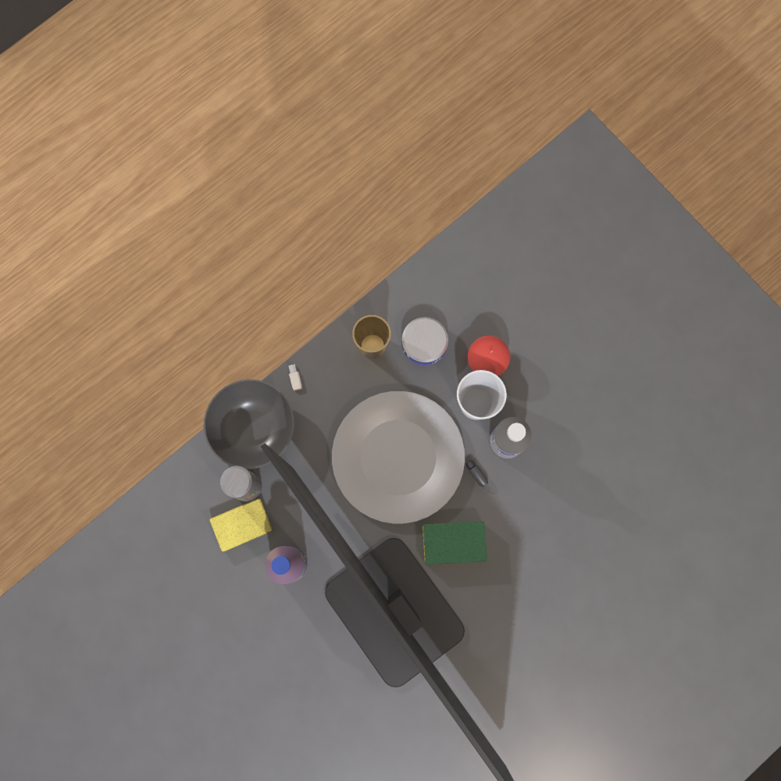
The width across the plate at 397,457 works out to 0.24 m.
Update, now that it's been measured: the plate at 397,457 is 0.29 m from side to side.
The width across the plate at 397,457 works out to 0.29 m.
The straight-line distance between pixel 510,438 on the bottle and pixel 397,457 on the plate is 0.28 m.
